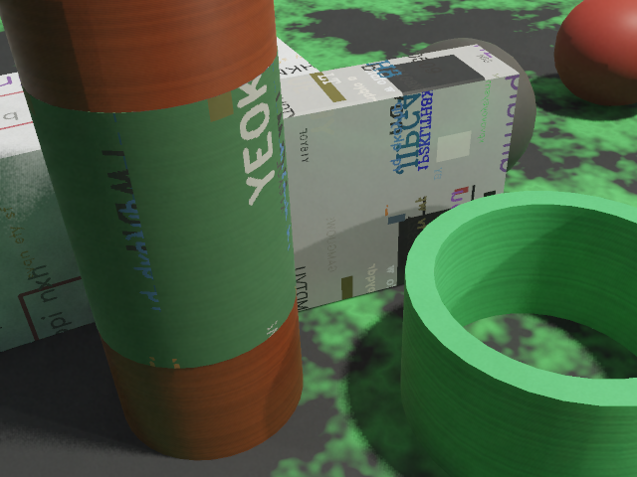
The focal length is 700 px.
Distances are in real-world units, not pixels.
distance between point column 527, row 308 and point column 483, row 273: 0.027 m
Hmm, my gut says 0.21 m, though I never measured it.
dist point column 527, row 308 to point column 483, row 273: 0.027 m
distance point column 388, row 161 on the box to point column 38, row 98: 0.121 m
